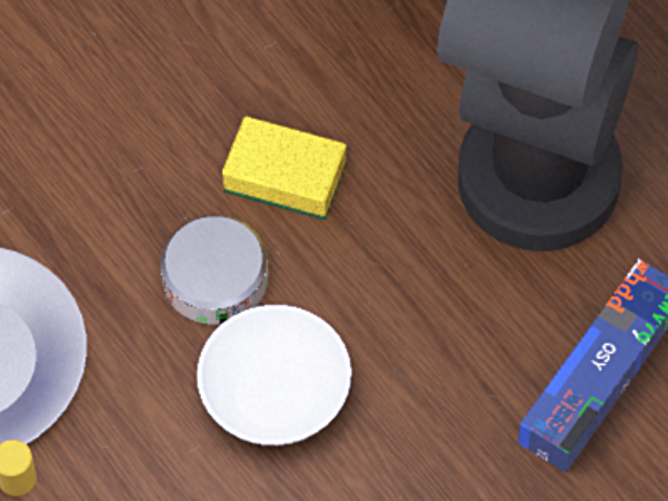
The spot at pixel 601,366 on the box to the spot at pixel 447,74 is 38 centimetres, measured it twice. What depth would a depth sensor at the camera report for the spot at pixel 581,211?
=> It's 272 centimetres away.
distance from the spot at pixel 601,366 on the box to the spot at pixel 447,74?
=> Using the given value, 38 centimetres.
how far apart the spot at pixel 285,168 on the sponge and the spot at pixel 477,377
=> Straight line: 28 centimetres.
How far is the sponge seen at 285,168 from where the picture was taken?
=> The depth is 275 centimetres.
